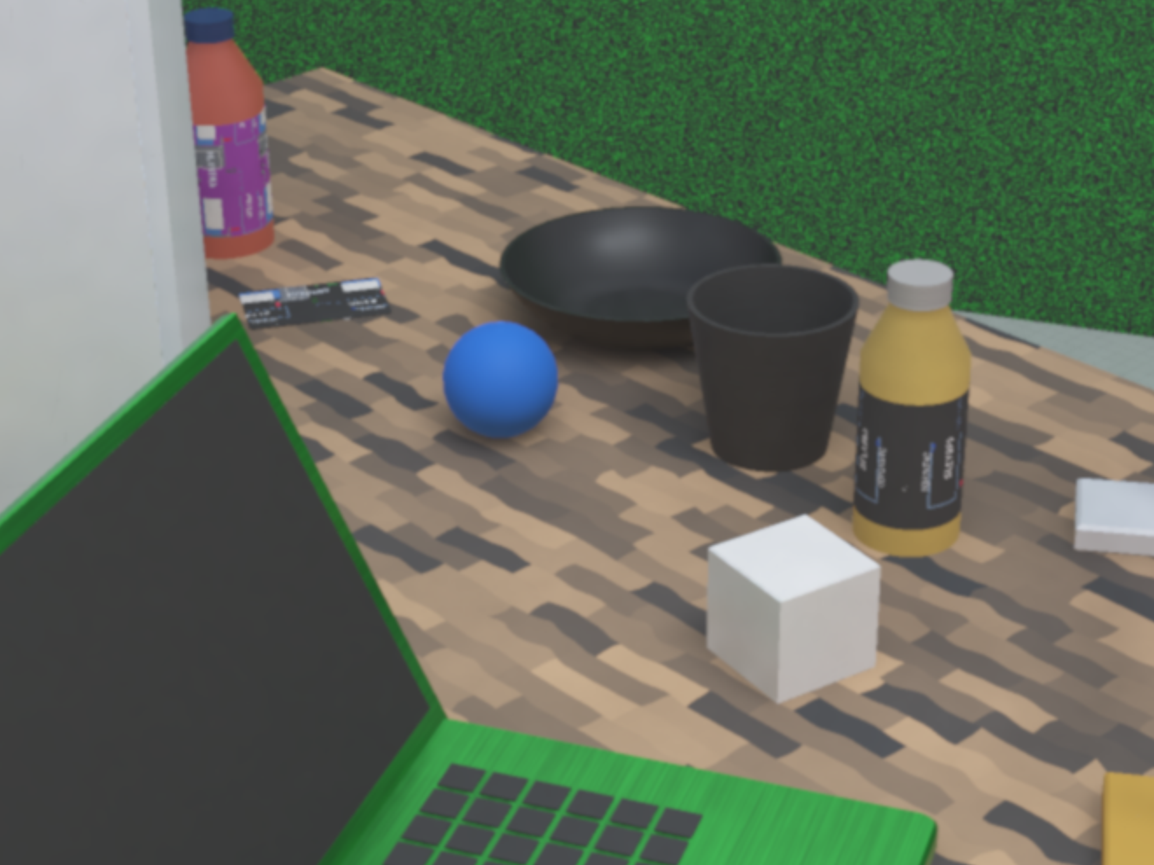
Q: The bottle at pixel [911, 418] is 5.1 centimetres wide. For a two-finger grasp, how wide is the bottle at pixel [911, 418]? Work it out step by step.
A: Physical size ≈ 5.1 cm, as given
No estimate is needed, so the answer is 5.1 cm.
